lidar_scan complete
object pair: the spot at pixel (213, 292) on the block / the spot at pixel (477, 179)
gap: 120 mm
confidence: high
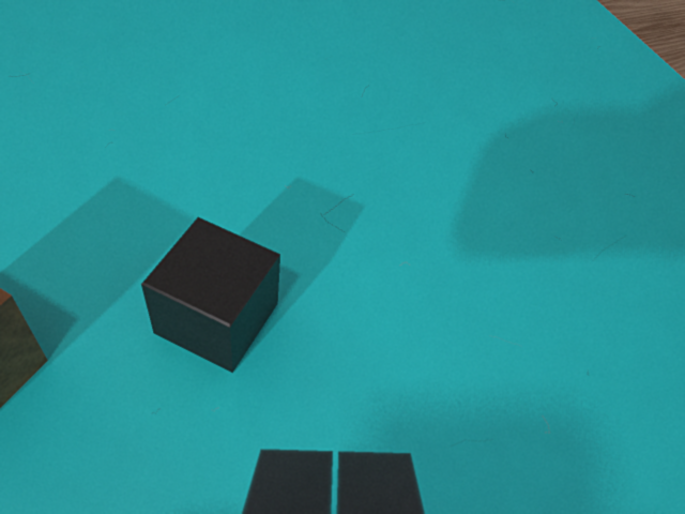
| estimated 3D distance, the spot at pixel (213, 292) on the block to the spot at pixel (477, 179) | 120 mm |
